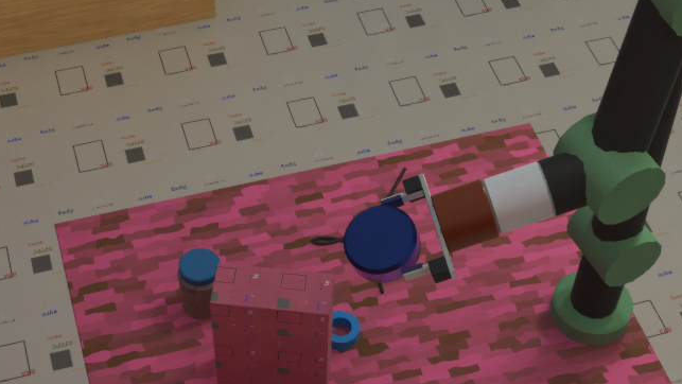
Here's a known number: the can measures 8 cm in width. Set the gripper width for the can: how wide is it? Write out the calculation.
Real span ≈ 8.0 cm (as stated)
So the width is 8.0 cm.
